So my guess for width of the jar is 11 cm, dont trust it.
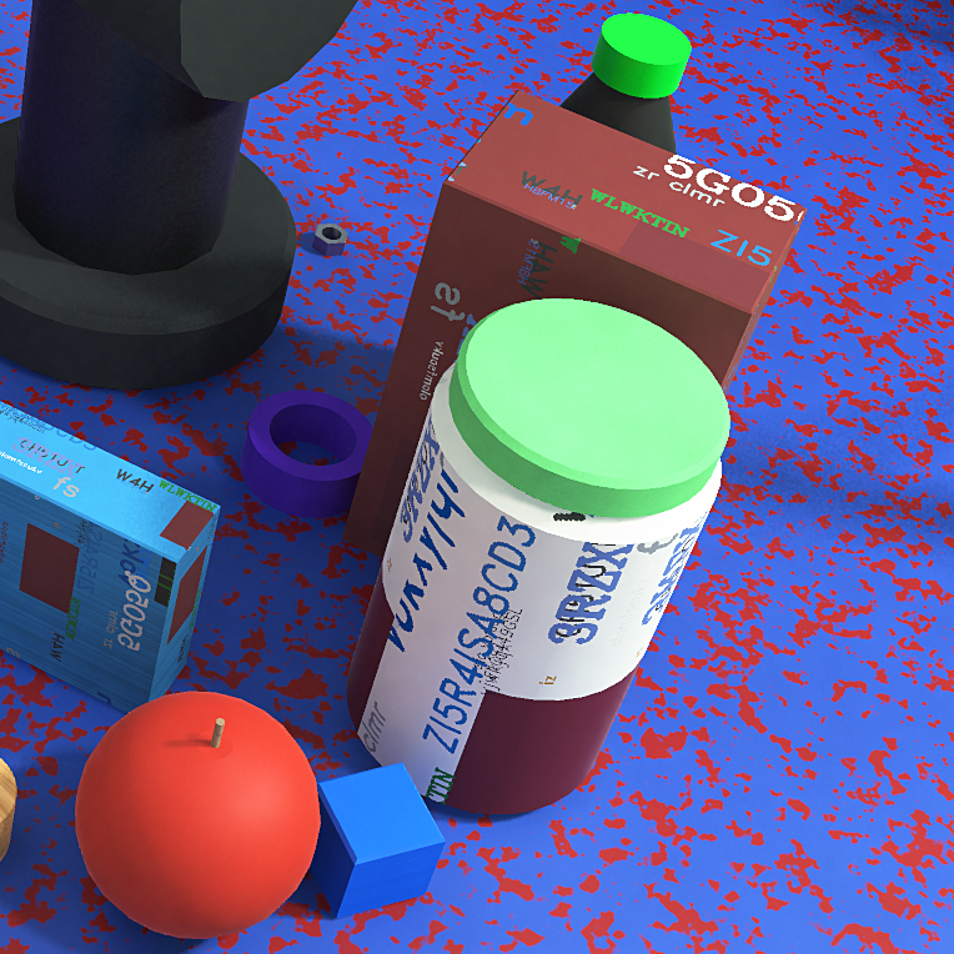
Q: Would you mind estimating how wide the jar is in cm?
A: 8.2 cm
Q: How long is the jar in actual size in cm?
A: 16.3 cm
